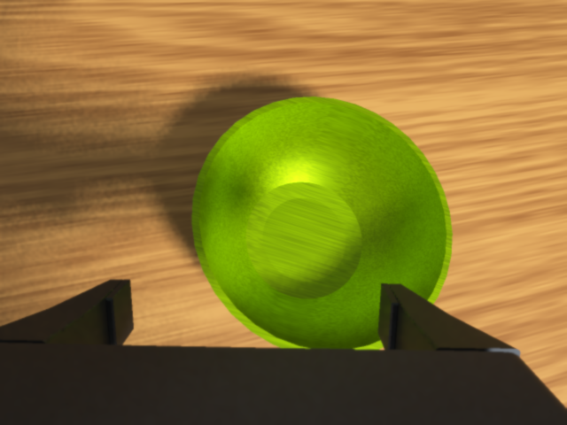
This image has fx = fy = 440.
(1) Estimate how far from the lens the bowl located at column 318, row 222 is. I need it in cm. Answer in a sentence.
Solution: The camera is separated from the bowl located at column 318, row 222 by 23.5 centimeters.
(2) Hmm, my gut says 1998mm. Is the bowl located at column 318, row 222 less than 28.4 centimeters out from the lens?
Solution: yes
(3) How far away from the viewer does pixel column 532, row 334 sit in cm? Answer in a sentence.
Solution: In camera coordinates, pixel column 532, row 334 has a depth of 24.7 centimeters.
